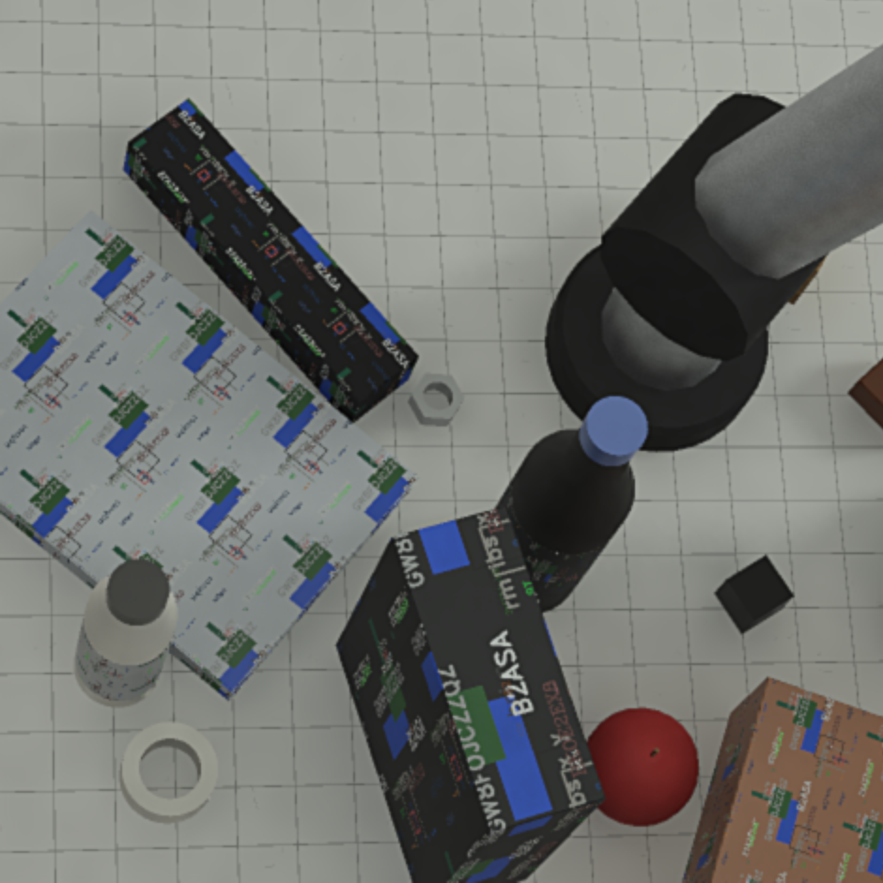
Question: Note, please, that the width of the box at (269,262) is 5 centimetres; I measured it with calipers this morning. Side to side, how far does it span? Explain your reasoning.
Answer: Actual span = 5.0 cm, as given
There's nothing to calculate: the width is 5.0 cm.
